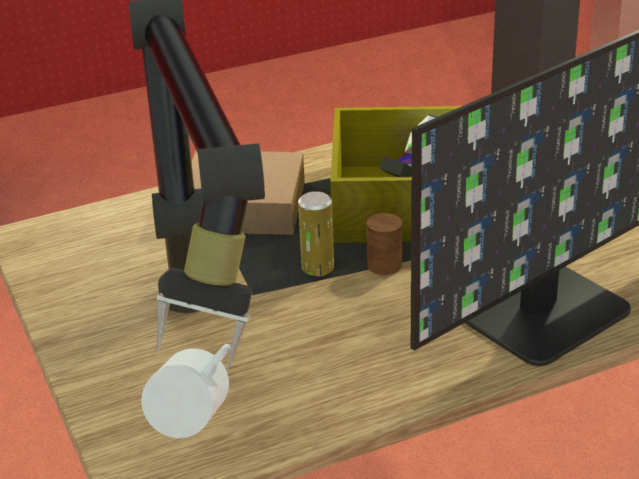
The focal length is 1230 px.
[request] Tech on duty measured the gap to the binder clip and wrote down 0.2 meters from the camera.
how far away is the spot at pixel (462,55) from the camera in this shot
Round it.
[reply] 4.7 meters
